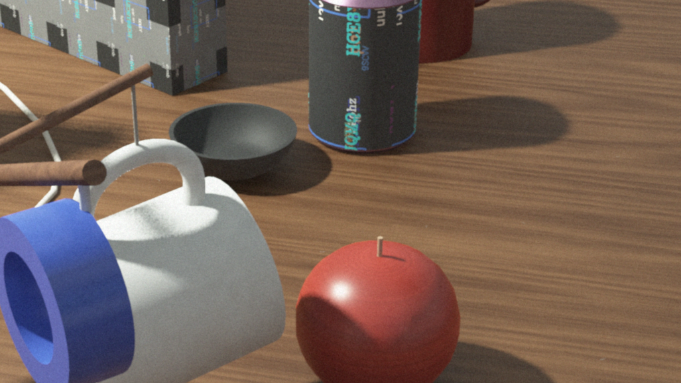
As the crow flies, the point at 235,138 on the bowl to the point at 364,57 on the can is 107 millimetres.
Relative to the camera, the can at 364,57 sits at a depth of 854 millimetres.
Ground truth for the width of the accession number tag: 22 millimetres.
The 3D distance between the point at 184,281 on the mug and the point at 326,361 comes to 101 millimetres.
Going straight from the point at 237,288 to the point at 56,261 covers 233 millimetres.
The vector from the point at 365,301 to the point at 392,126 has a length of 284 millimetres.
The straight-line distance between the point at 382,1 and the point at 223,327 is 333 millimetres.
